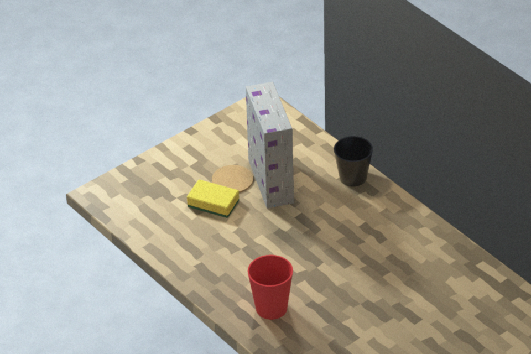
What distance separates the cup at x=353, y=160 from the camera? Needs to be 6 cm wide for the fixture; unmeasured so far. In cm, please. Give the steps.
Actual size ≈ 6.9 cm
Opposite edges: (336, 161), (370, 161)
Size in the image = 370 − 336 = 34 px
Focal length ≈ 2110 px
Distance = focal length × actual size / size in the image = 2110 × 6.9 / 34 = 428.2 cm
